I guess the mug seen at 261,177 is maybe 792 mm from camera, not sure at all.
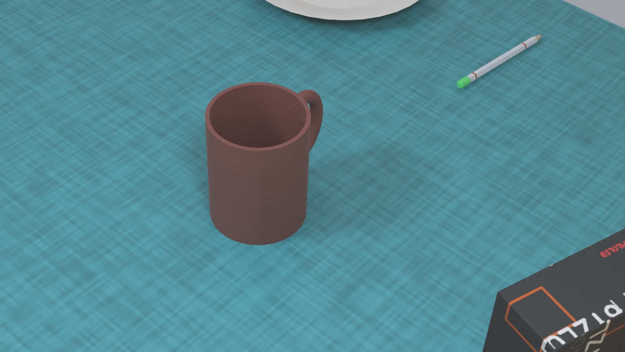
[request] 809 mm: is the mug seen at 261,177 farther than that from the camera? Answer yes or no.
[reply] no
